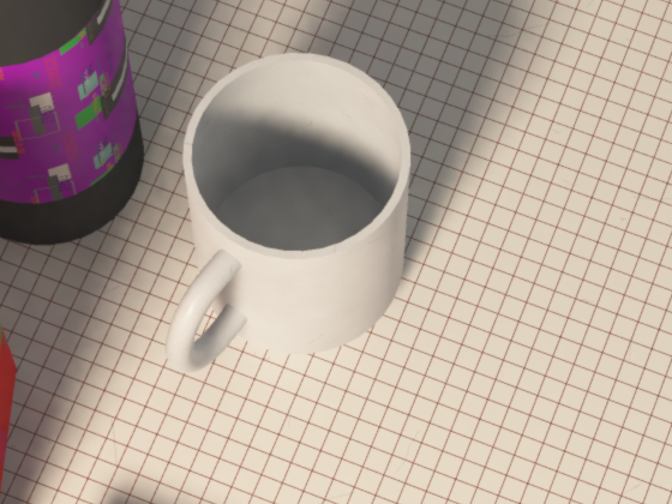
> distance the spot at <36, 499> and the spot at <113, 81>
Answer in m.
0.16
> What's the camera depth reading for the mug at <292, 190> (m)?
0.93
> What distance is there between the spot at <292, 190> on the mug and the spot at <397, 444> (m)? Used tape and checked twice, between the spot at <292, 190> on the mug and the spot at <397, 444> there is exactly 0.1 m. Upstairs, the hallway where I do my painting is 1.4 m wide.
0.1
